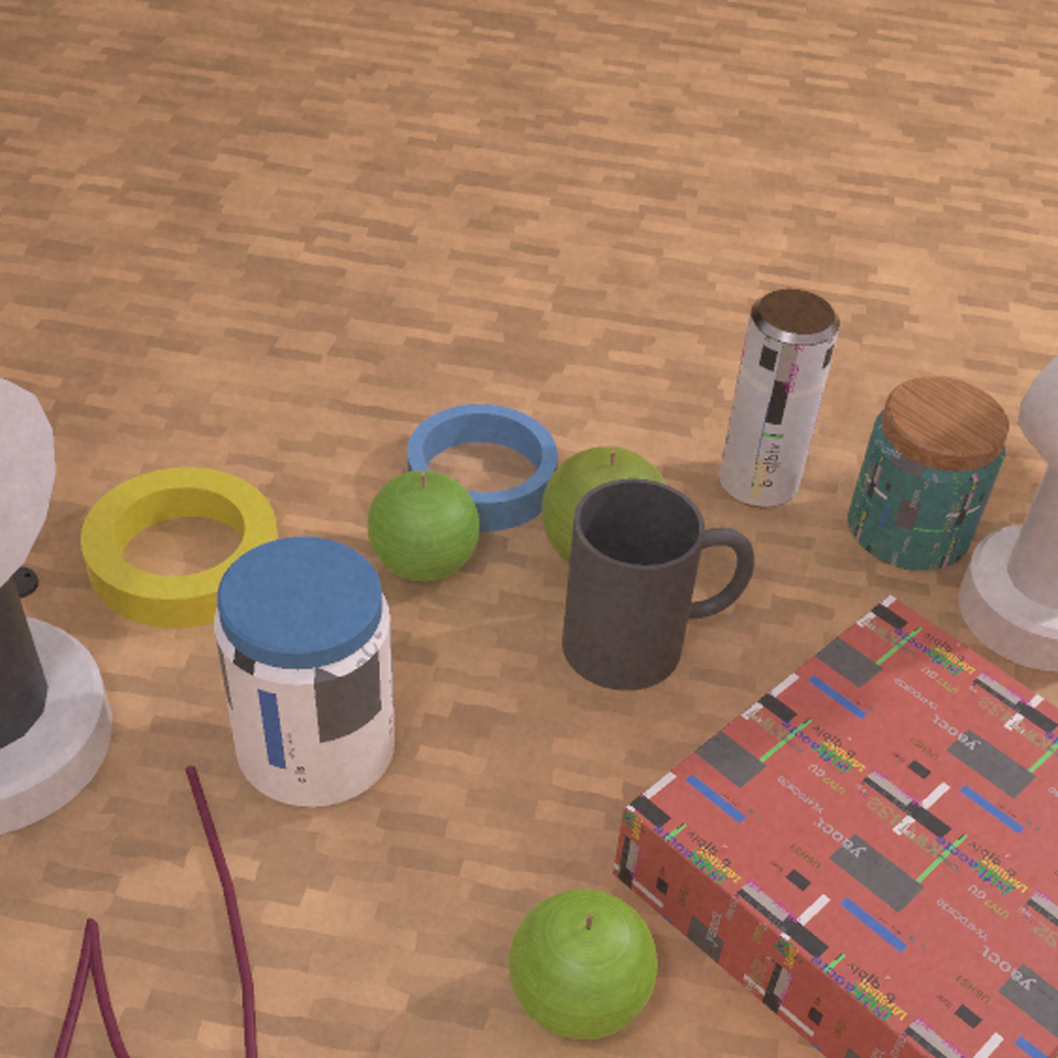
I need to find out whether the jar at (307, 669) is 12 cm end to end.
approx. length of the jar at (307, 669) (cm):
14
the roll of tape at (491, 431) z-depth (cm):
95
